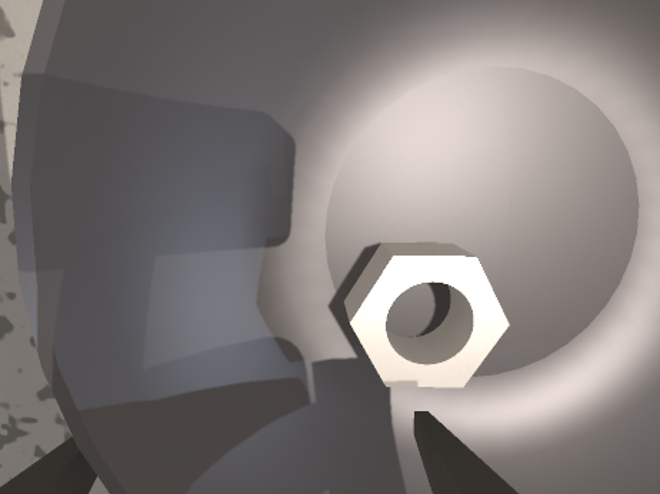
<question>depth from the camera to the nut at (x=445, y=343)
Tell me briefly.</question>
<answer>Around 0.115 m.</answer>
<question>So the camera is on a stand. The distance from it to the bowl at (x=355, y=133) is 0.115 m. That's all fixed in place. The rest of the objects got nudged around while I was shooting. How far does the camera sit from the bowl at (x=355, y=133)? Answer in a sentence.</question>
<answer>The camera is 0.115 m from the bowl at (x=355, y=133).</answer>
